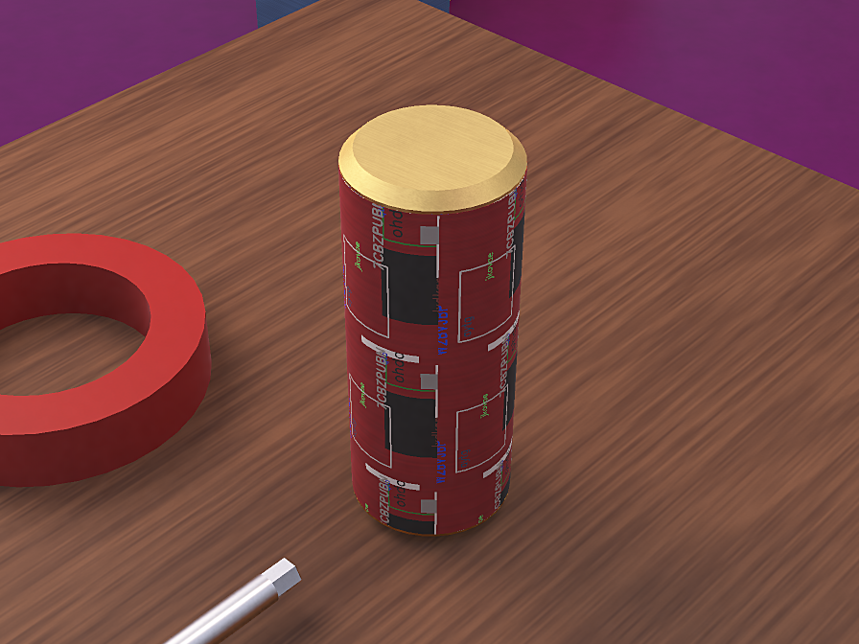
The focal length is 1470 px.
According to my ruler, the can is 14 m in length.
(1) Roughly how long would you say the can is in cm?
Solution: 14 m can't be right. It looks like about 13.8 cm.
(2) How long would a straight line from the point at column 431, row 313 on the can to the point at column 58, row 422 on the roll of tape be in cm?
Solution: 14.6 cm
